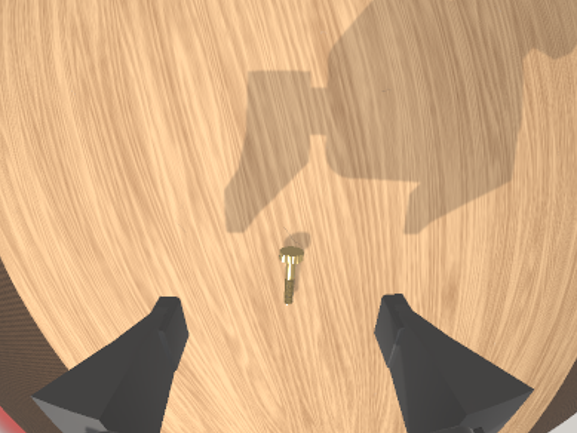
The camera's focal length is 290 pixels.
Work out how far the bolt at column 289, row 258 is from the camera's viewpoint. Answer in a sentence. The bolt at column 289, row 258 sits about 13.2 cm away.
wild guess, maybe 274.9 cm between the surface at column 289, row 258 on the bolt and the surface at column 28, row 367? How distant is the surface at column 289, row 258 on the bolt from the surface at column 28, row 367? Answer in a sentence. My estimate is 268 cm.
